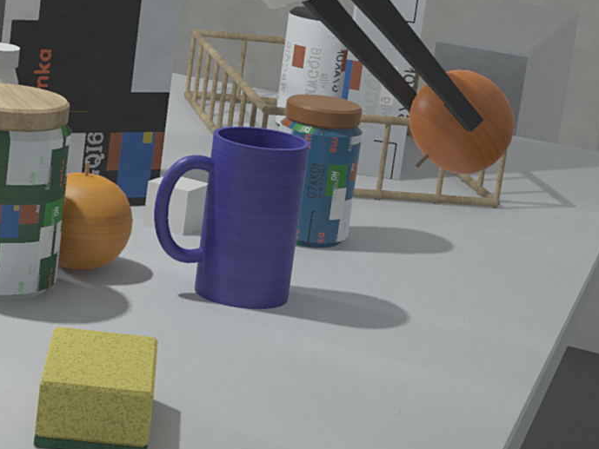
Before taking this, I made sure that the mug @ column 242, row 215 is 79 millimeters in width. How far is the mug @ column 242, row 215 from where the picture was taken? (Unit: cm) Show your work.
Actual size: about 7.9 cm (given)
Edges: (155, 205), (297, 224)
Apparent size = sqrt((297 - 155)^2 + (224 - 205)^2) = 143 px
Focal length: about 1790 px
Depth = focal length * actual size / apparent size = 1790 * 7.9 / 143 = 98.9 cm
